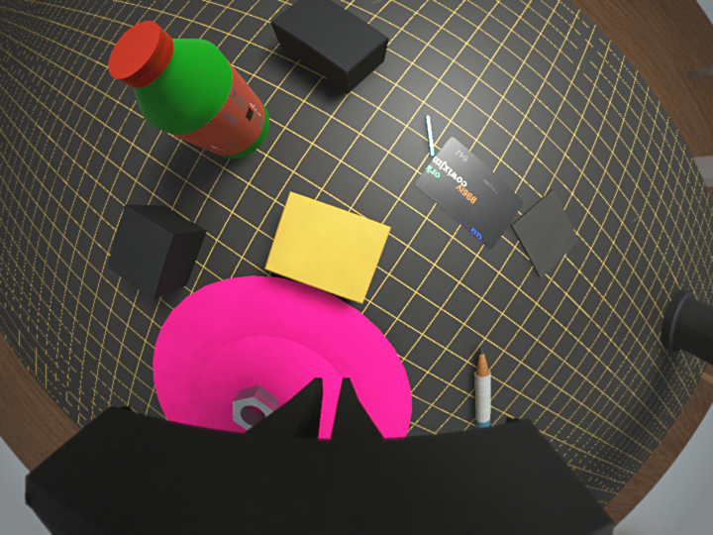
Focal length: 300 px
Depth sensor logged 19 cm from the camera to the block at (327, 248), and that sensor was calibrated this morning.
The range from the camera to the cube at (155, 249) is 17.9 cm.
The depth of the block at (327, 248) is 19 cm.
